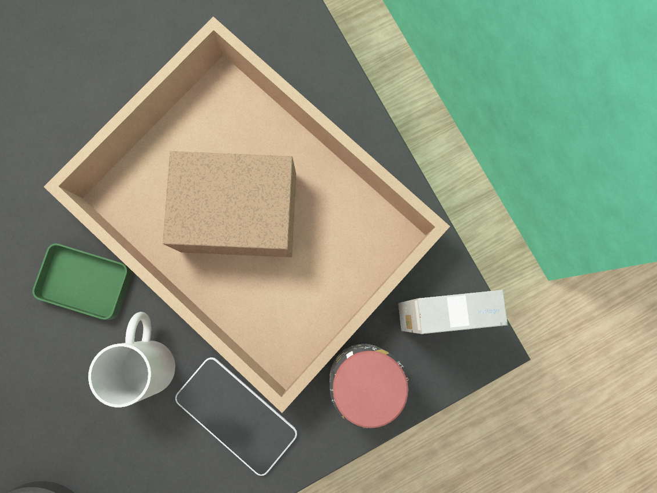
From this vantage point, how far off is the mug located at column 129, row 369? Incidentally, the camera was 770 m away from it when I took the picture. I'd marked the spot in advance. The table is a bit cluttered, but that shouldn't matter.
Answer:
That 770 m doesn't fit this picture. I'd estimate 768mm.
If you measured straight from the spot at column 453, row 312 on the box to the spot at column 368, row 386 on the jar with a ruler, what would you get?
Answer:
Approximately 126mm.
